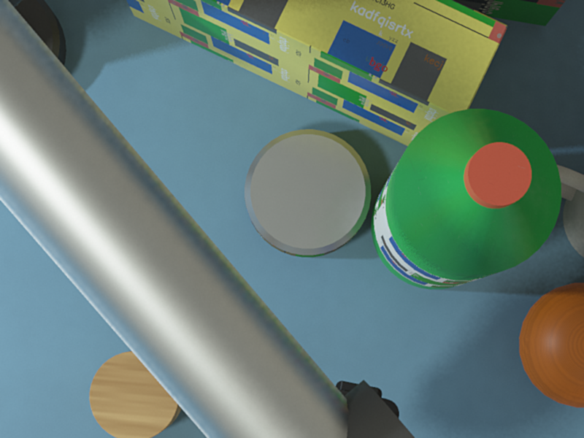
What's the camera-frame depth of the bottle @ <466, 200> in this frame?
68.8 cm.

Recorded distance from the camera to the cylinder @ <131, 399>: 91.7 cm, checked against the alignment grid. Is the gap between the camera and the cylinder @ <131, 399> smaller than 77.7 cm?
No.

